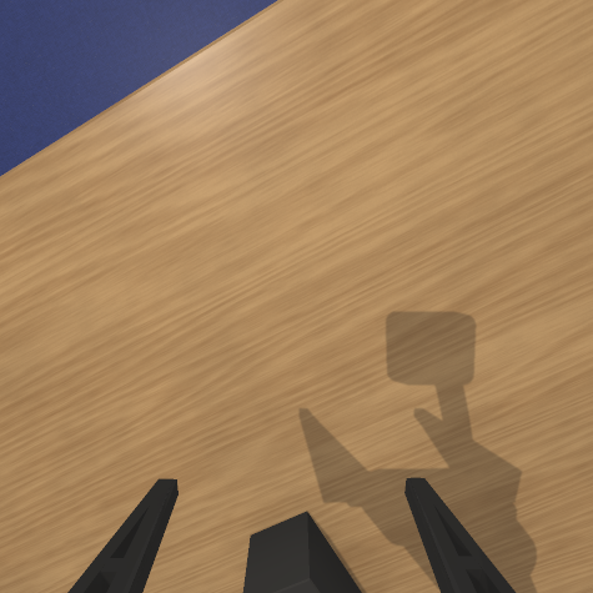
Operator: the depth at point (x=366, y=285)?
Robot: 21.5 centimeters
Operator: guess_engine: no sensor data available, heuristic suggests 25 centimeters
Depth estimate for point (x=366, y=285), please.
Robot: 21.5 centimeters
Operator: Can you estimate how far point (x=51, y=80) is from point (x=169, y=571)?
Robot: 121.3 centimeters
